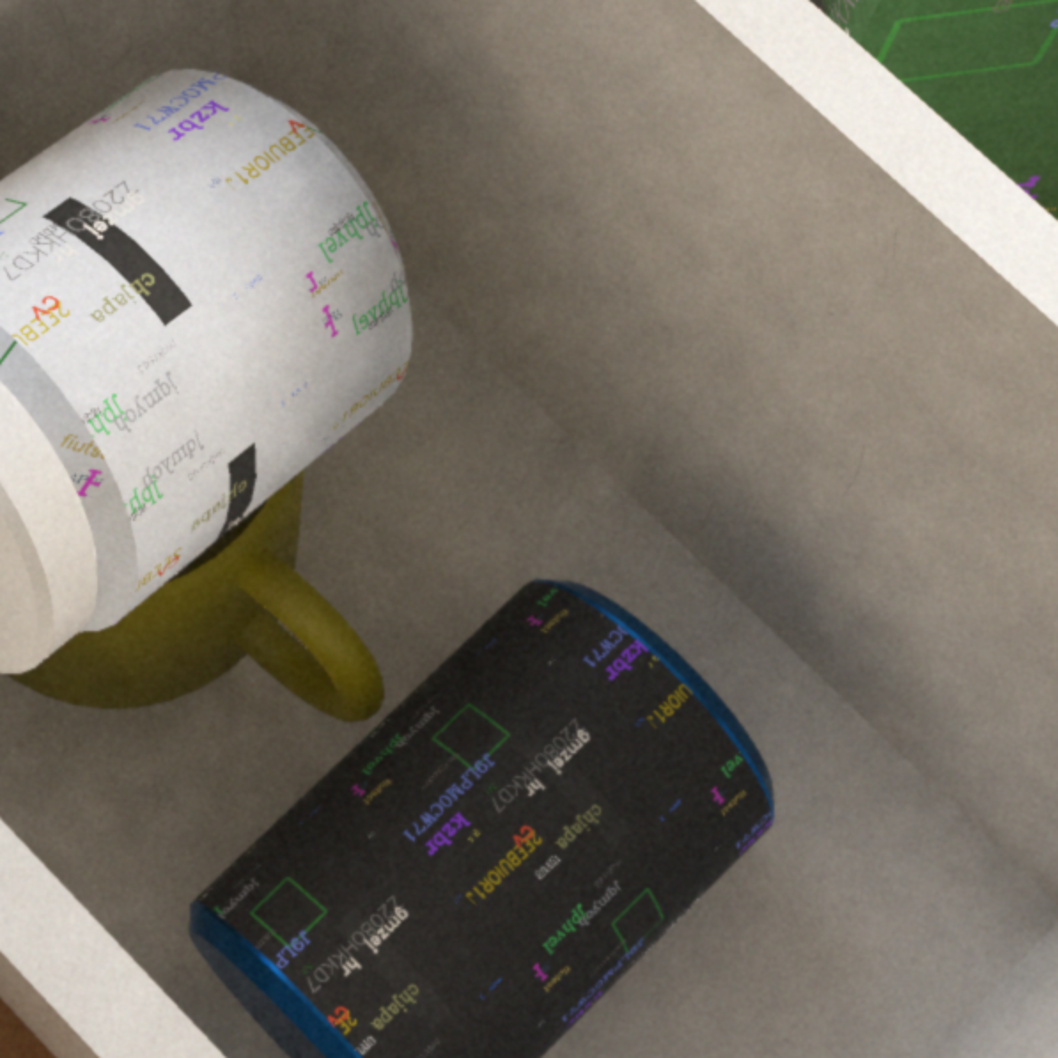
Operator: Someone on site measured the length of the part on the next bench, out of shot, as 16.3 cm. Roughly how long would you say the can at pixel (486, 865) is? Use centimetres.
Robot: about 11.7 cm
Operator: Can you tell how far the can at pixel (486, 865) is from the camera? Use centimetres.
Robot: about 55.9 cm
